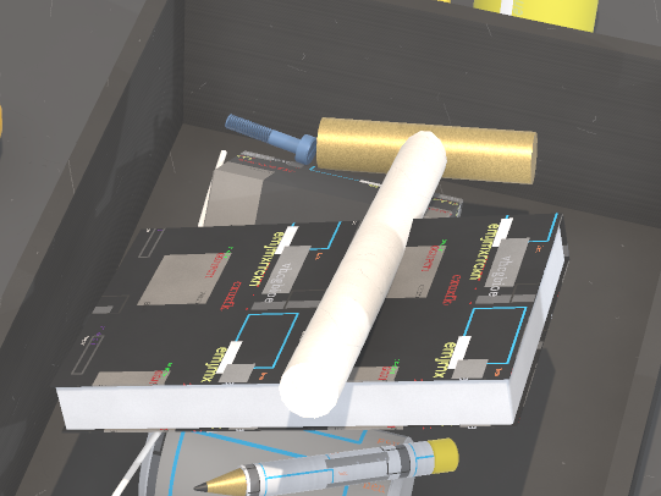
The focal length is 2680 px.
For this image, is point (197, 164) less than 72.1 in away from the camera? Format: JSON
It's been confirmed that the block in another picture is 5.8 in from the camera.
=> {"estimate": true}
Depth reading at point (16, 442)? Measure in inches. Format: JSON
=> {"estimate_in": 50.6}
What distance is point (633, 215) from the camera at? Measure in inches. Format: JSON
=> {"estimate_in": 57.4}
